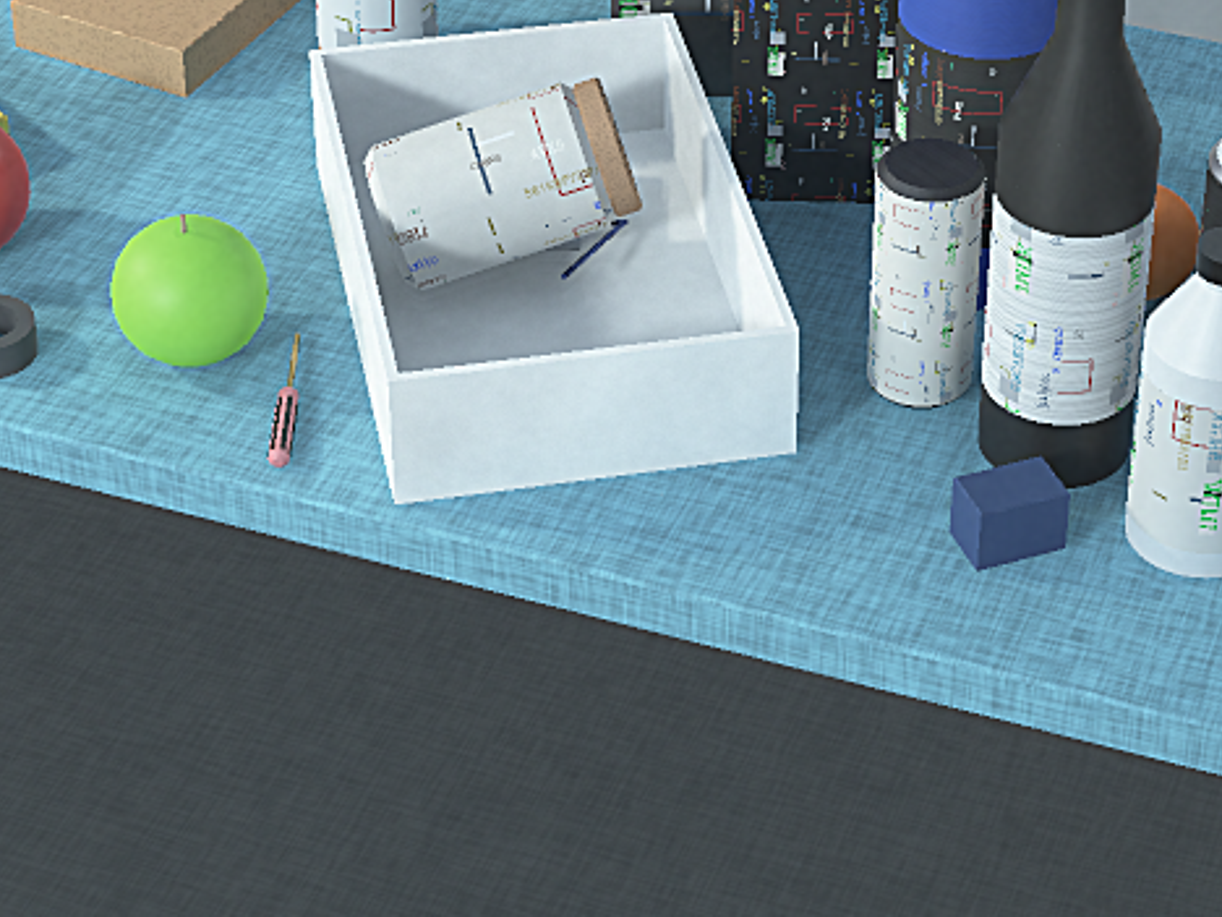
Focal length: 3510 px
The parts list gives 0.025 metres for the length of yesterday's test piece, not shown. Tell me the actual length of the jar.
Roughly 0.13 metres.
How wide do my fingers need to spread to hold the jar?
roughly 0.08 metres
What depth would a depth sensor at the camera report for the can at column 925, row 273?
Depth: 1.72 metres.
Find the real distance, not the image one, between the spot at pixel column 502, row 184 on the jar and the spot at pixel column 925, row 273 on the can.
approx 0.23 metres
